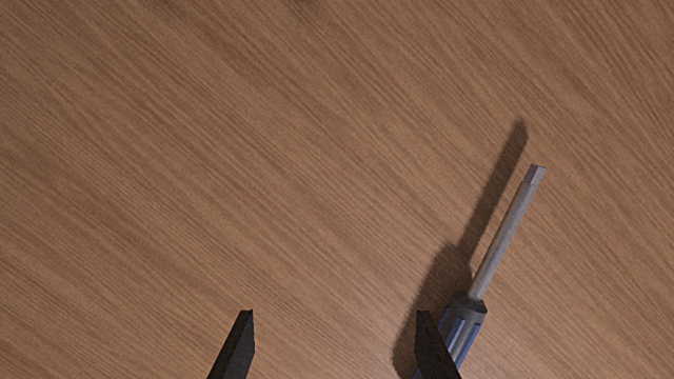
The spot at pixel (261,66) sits 160 millimetres from the camera.
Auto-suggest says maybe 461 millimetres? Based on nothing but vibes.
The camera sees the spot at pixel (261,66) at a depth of 160 millimetres.
